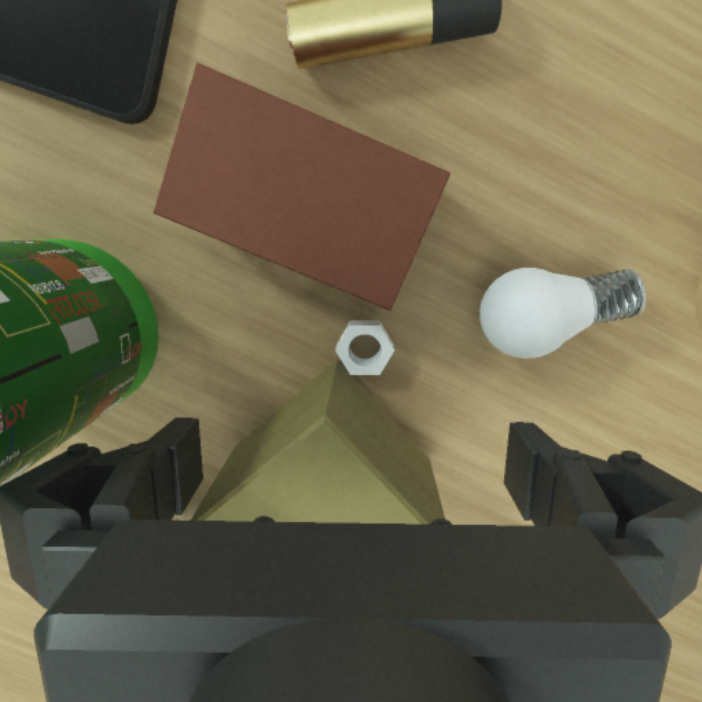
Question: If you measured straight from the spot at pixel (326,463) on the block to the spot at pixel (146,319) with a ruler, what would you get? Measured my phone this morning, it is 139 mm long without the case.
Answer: Somewhere around 93 mm.

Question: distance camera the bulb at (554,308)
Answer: About 147 mm from the camera.

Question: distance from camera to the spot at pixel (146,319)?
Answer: The depth is 176 mm.

